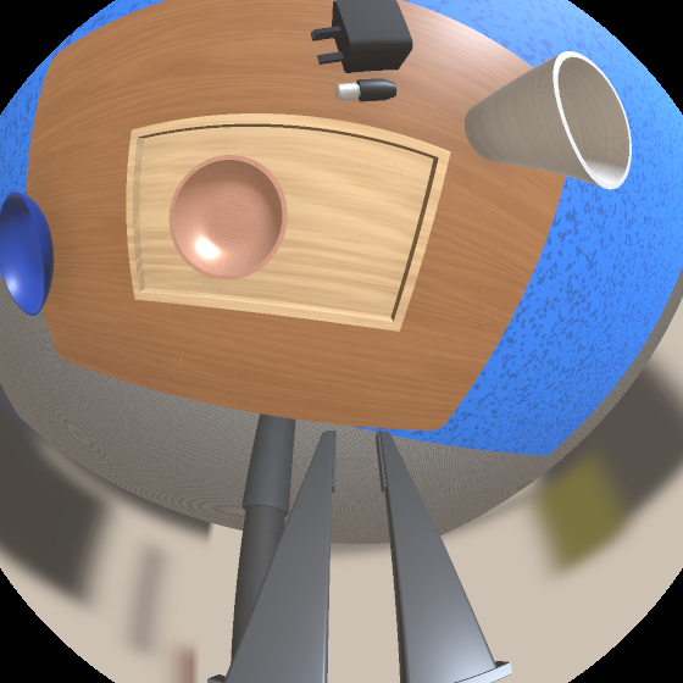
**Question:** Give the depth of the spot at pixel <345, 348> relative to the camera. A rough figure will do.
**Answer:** 22 centimeters

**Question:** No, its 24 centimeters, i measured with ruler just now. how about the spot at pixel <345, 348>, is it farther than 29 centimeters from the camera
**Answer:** no

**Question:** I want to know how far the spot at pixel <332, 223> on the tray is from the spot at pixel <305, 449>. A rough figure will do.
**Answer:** 198 centimeters

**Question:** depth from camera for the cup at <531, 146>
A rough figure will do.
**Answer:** 8 centimeters

